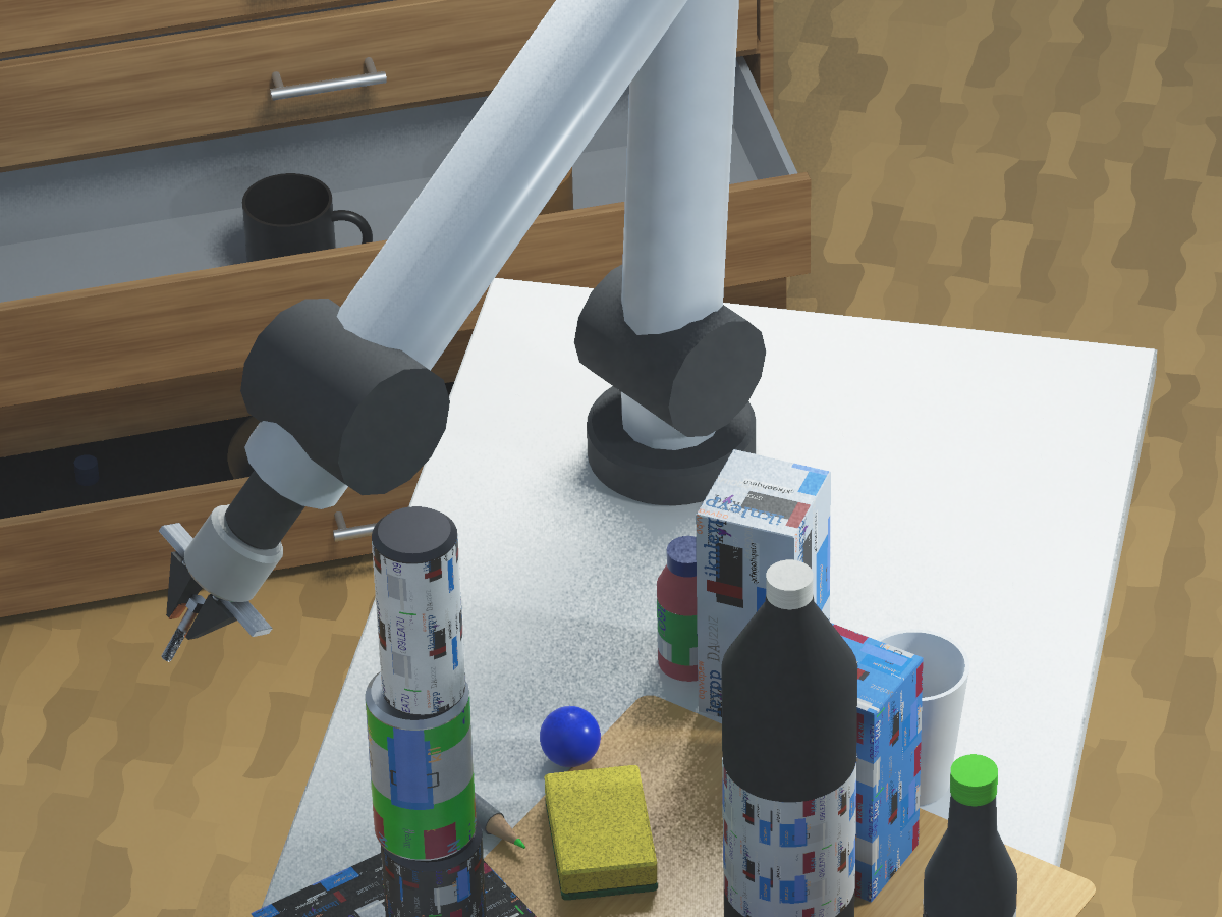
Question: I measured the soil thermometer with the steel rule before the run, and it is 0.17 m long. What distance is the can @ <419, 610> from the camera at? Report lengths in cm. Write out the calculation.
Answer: Real size ≈ 5.2 cm
Edges: (376, 613), (461, 608)
Size in pixels = sqrt((461 - 376)^2 + (613 - 608)^2) = 85 px
Focal length ≈ 5000 px
Distance = focal length * real size / size in pixels = 5000 * 5.2 / 85 = 305.9 cm
